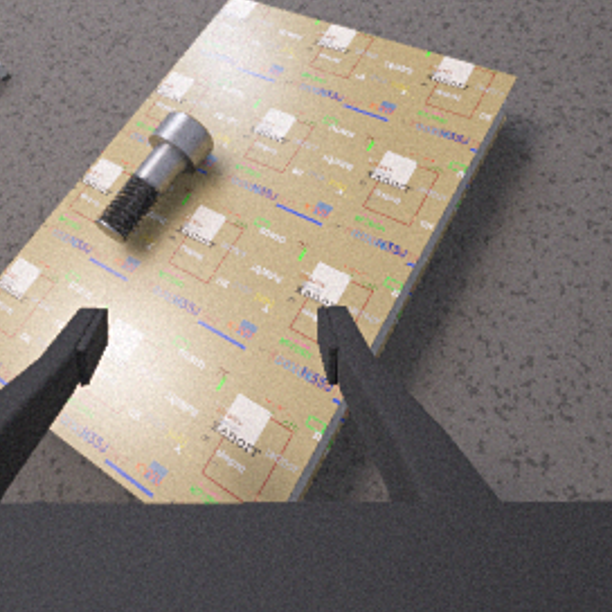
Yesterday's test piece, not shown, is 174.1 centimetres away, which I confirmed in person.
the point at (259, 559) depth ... 7.3 centimetres
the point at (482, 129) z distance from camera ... 25.7 centimetres
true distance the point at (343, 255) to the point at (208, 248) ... 5.4 centimetres
